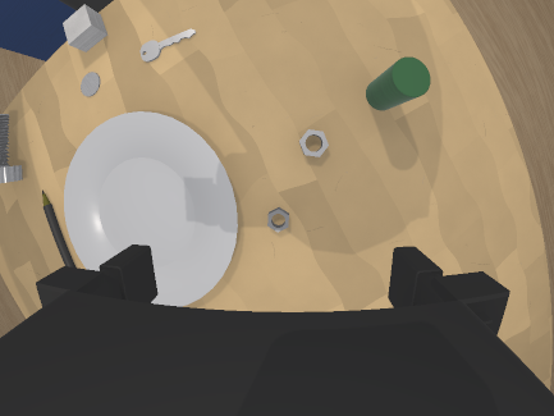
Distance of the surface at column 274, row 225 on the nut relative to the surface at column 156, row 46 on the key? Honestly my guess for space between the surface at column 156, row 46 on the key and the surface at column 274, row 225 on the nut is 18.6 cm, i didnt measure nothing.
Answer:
17.9 cm
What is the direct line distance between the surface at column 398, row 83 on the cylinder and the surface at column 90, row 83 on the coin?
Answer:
25.4 cm
